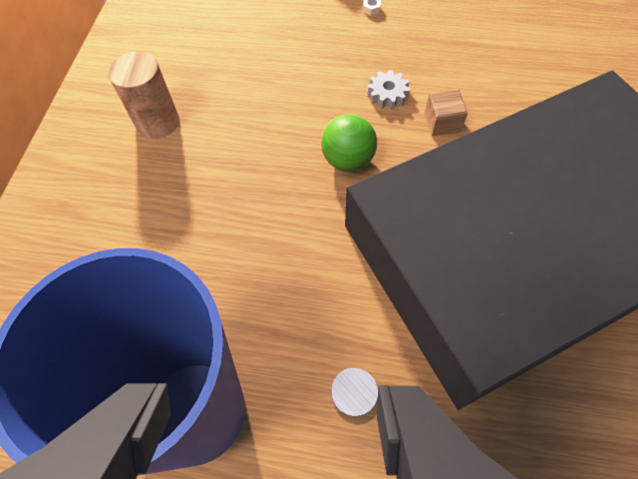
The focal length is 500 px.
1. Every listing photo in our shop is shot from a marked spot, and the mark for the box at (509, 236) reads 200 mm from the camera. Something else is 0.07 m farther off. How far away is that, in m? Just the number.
0.27
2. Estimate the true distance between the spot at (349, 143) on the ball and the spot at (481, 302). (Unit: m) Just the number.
0.098
